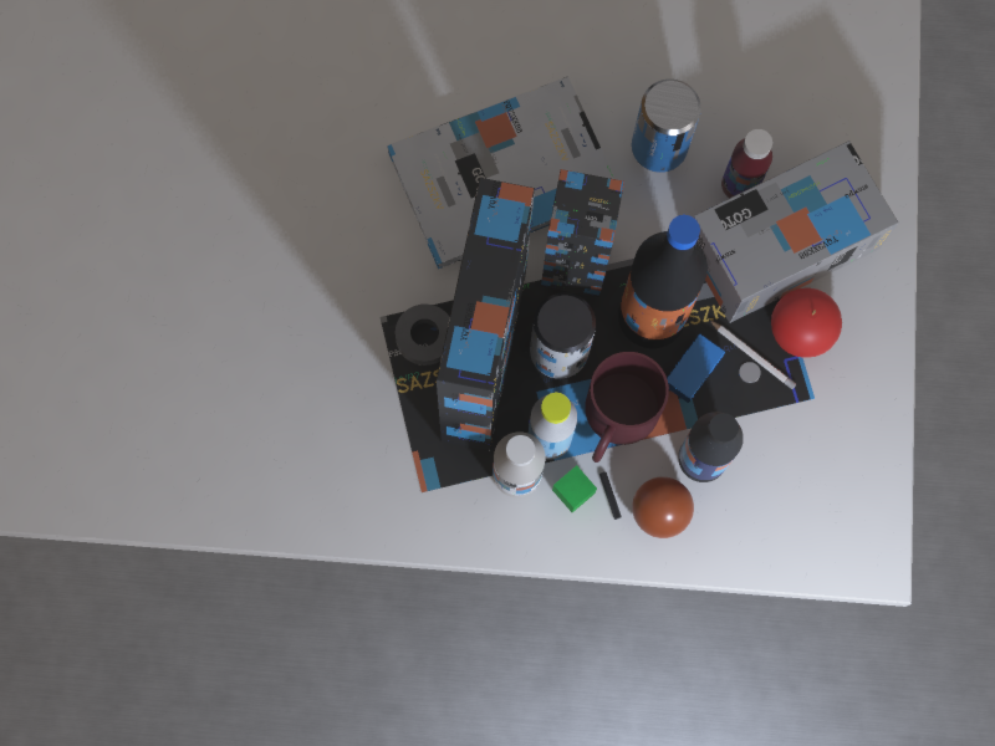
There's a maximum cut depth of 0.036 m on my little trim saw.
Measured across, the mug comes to 0.1 m.
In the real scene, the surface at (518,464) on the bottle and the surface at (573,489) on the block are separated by 0.11 m, point to point.
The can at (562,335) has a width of 0.06 m.
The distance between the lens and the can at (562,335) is 1.77 m.
